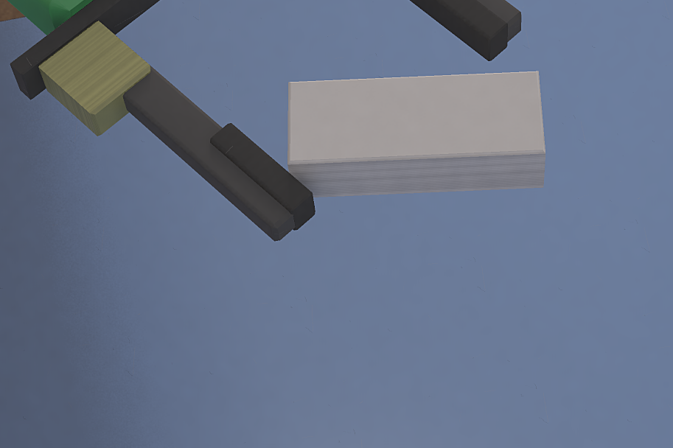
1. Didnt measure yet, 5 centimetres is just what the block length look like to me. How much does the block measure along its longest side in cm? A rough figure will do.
7
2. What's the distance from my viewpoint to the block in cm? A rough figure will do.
49
